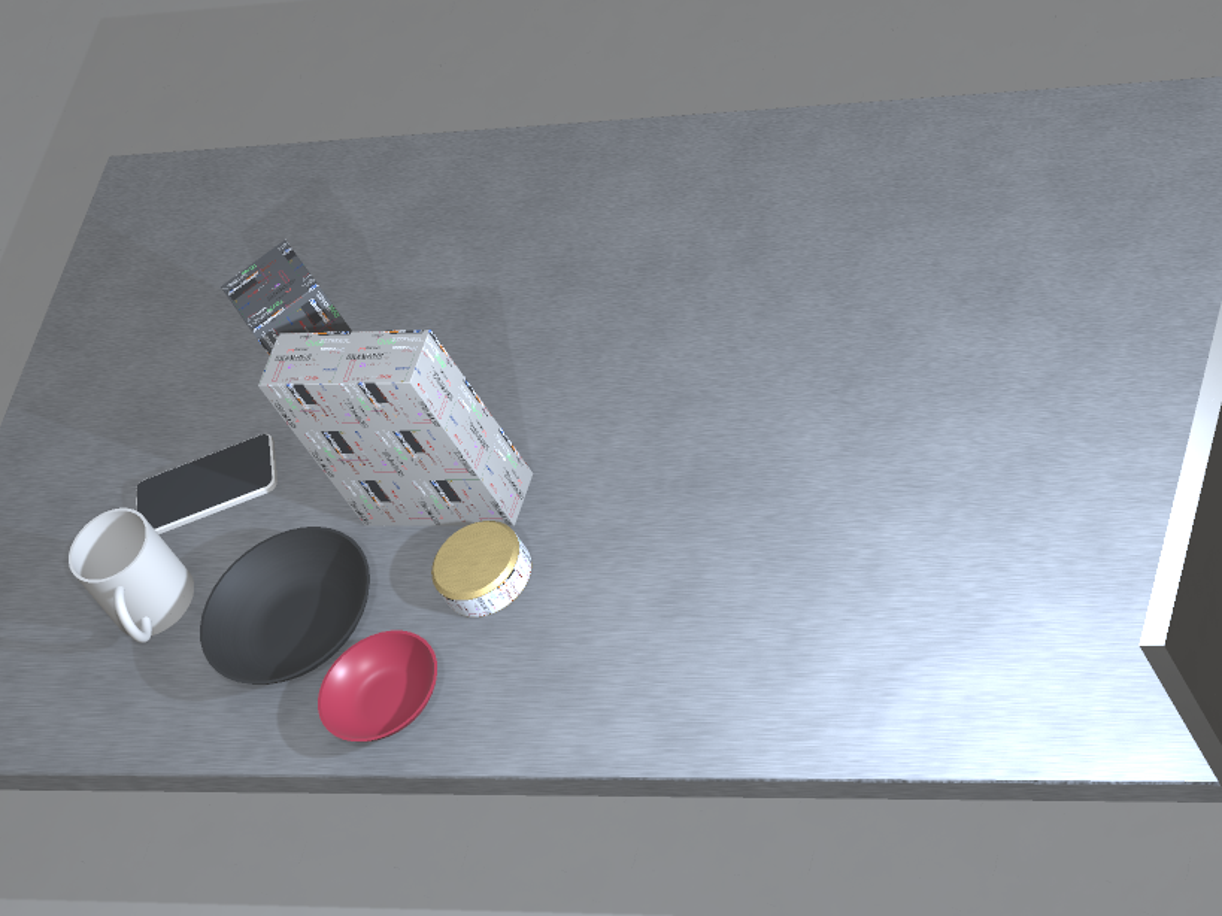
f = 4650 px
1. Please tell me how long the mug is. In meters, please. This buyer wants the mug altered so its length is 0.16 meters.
0.12 meters
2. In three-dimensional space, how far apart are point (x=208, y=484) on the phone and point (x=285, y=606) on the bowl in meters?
0.19 meters
